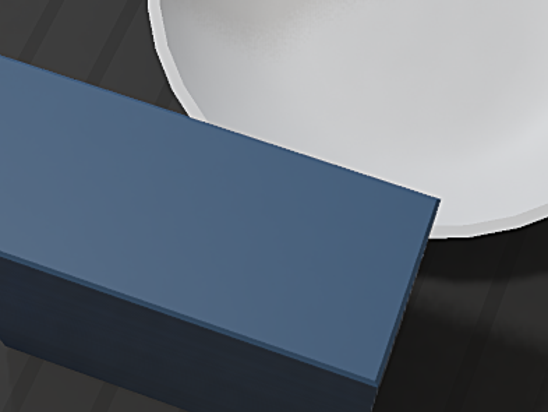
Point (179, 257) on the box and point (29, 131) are 38 millimeters apart.
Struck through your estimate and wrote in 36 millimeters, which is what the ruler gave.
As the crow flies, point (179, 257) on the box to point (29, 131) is 36 millimeters.
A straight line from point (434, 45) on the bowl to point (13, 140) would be 129 millimeters long.
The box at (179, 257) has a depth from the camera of 216 millimeters.
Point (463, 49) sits 316 millimeters from the camera.
